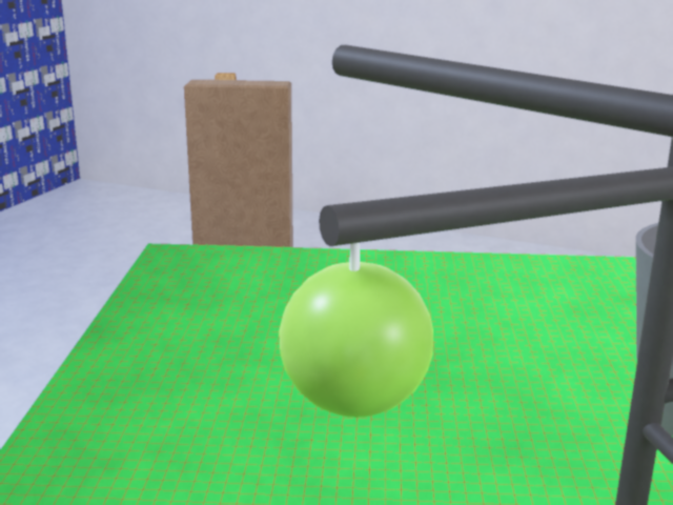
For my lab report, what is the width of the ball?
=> Approximately 1.6 inches
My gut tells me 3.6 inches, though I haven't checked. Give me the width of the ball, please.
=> Approximately 1.6 inches
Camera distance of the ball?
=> Approximately 8.7 inches
